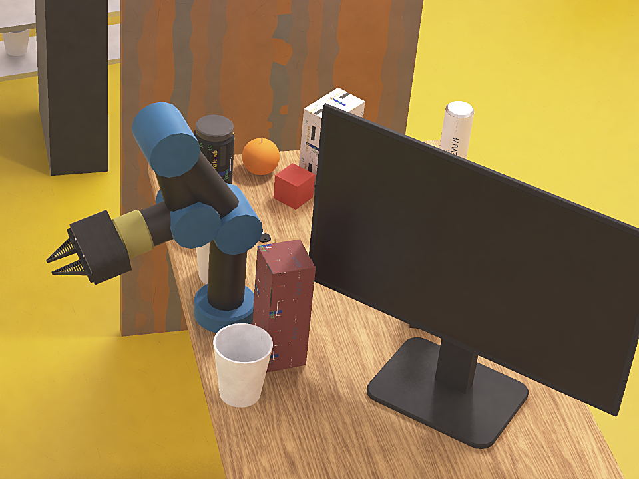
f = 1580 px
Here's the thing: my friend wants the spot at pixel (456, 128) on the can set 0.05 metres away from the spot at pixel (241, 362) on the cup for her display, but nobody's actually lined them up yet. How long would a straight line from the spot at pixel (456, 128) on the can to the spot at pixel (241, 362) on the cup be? Close to 0.75 metres.
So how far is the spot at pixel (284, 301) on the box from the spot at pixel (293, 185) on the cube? It comes to 0.44 metres.
